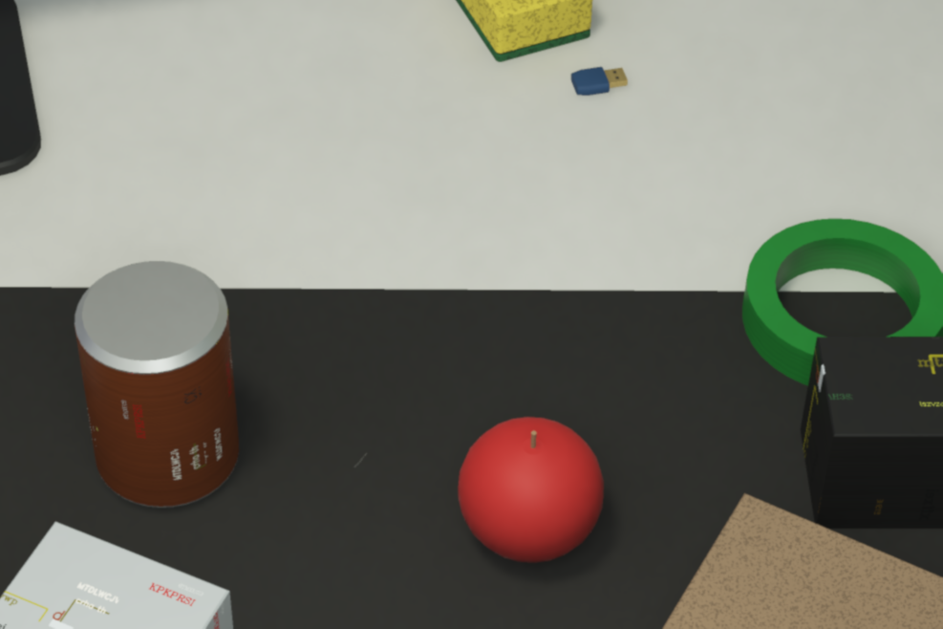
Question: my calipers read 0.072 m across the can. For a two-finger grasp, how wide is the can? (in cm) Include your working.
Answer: True size = 7.2 cm, as given
No estimate is needed, so the answer is 7.2 cm.
